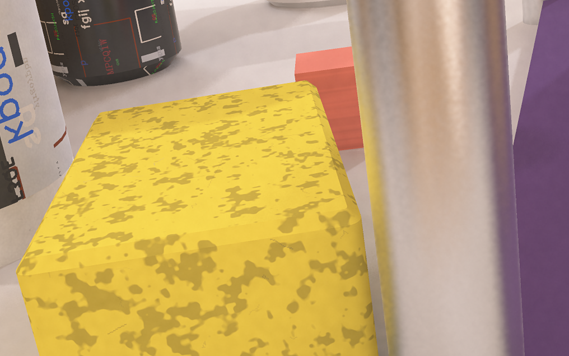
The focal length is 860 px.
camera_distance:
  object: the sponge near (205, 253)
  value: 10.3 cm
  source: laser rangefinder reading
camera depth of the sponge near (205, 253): 10.3 cm
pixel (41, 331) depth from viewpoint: 10.6 cm
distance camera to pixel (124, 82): 30.4 cm
